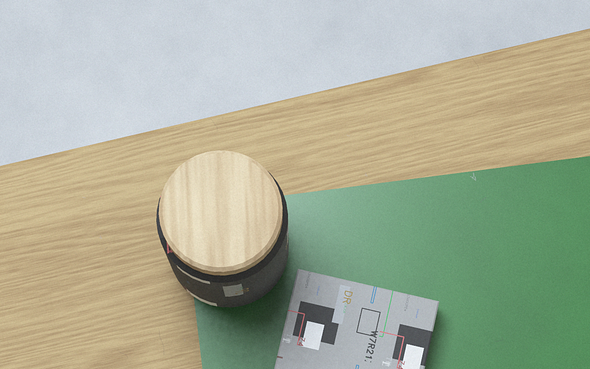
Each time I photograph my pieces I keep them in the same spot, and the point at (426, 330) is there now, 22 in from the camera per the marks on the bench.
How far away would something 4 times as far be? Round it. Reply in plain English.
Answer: That would be 88 in.
